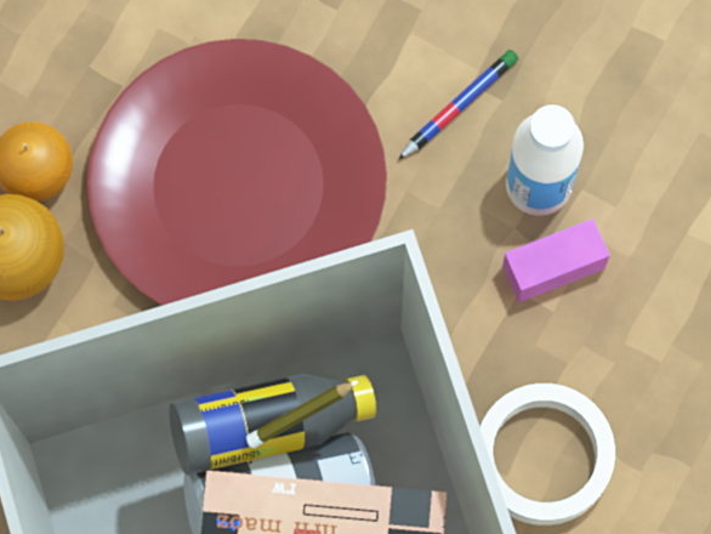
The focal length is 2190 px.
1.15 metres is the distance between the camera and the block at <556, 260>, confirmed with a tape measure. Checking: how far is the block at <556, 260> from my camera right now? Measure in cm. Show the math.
Distance = 115.0 cm (from the question)
There's nothing to calculate: the depth is 115.0 cm.
